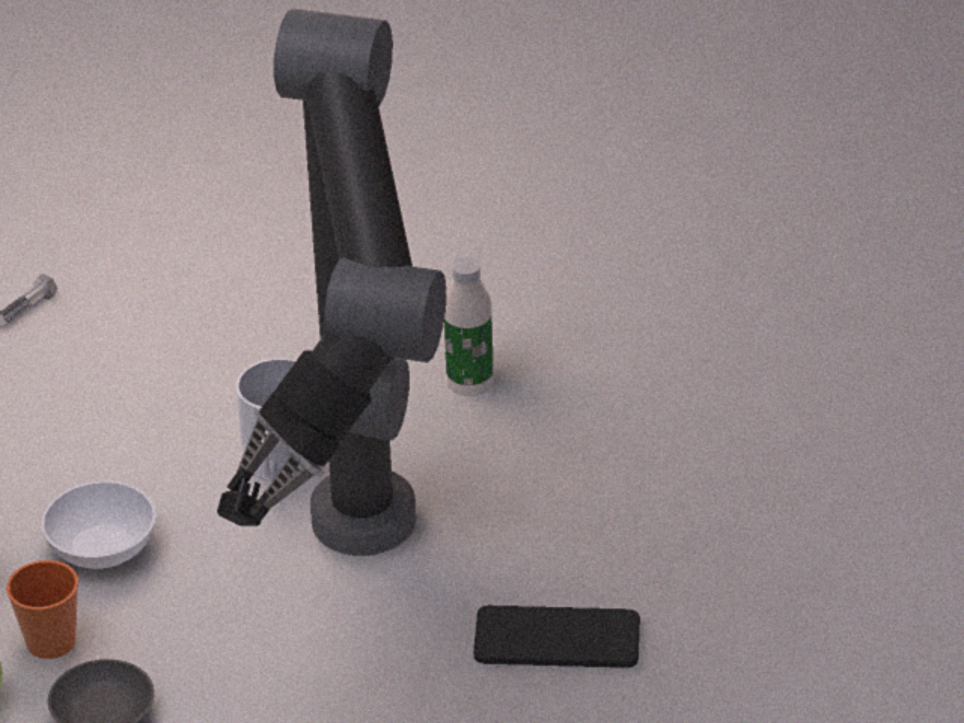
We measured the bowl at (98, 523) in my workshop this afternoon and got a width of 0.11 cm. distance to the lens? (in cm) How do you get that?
0.11 cm can't be right, so I'll go by the picture.
Real size ≈ 11.1 cm
Edges: (42, 524), (152, 524)
Size in the image = 152 - 42 = 110 px
Focal length ≈ 3160 px
Distance from the camera = focal length × real size / size in the image = 3160 × 11.1 / 110 = 318.9 cm
